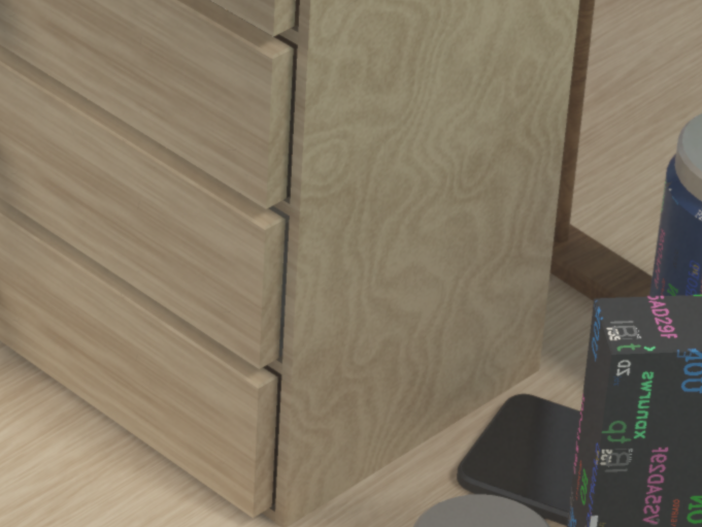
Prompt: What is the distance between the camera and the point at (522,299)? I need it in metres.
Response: I'd estimate 1.48 m.

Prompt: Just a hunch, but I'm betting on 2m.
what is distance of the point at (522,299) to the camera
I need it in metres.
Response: About 1.48 m.

